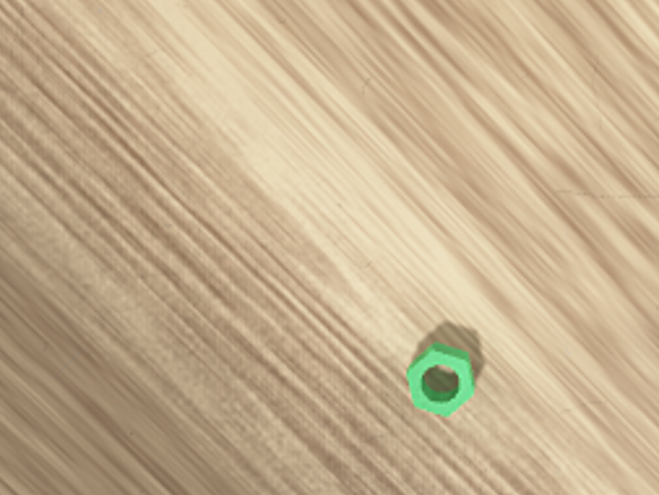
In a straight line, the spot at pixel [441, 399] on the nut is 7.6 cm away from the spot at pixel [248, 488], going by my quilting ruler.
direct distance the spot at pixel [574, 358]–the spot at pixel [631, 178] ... 6.4 cm
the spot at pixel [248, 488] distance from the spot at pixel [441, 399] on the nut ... 7.6 cm
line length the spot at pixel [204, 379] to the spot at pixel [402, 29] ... 13.6 cm
